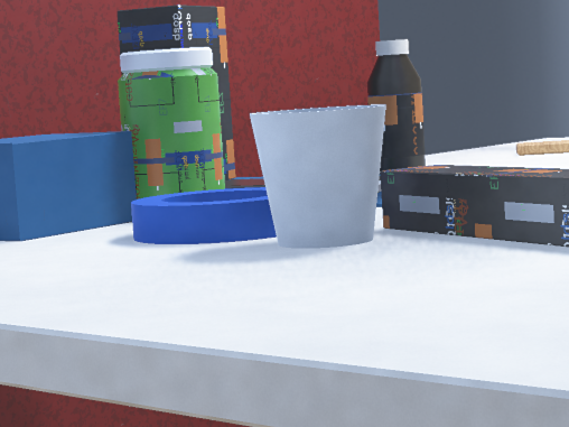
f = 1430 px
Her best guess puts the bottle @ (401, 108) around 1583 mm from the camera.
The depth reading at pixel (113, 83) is 1614 mm.
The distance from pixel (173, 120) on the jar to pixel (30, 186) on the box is 124 mm.
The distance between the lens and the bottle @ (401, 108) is 1311 mm.
